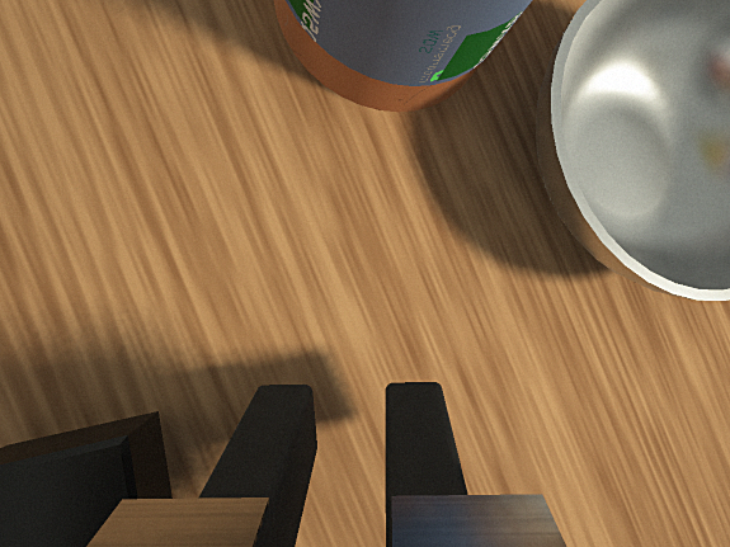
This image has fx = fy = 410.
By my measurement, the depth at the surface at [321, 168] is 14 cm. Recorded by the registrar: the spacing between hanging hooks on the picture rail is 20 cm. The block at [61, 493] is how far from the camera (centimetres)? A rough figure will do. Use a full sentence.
The block at [61, 493] is at a depth of 9 cm.
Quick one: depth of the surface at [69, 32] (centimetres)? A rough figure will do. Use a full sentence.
The distance from the camera to the surface at [69, 32] is 13 cm.
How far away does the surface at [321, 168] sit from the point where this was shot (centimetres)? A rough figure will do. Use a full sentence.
The range from the camera to the surface at [321, 168] is 14 cm.
